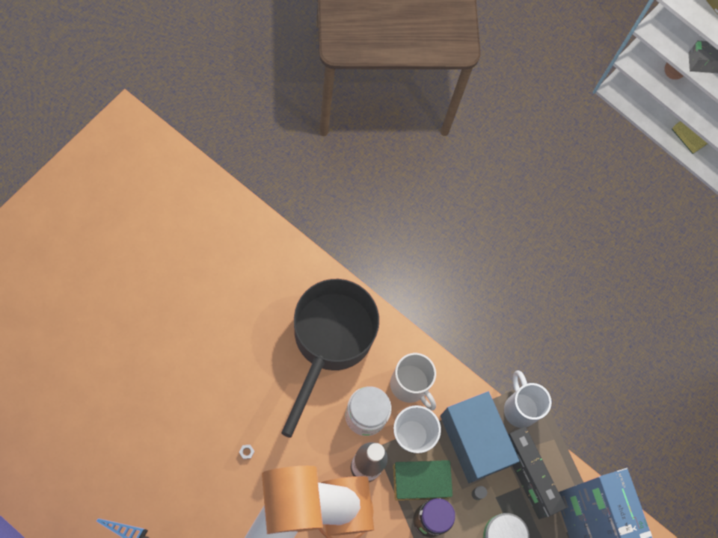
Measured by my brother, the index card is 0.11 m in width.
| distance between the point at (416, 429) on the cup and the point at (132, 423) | 0.57 m |
